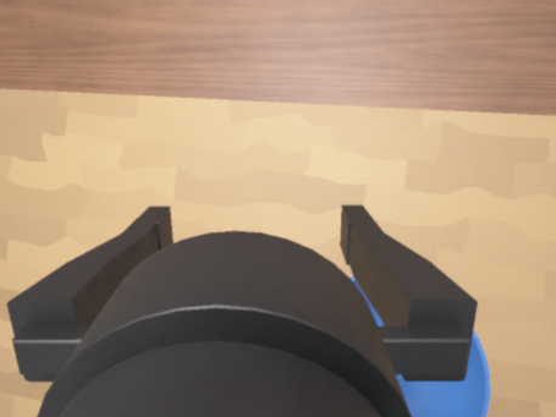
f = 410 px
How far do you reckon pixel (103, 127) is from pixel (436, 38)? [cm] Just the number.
30.1
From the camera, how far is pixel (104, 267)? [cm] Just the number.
12
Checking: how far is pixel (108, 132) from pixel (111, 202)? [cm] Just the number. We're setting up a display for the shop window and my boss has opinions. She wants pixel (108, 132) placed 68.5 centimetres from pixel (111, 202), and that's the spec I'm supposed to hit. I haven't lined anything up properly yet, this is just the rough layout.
6.4
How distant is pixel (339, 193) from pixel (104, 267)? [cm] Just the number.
24.4
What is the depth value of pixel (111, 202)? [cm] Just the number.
37
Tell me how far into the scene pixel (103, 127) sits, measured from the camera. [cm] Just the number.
37.3
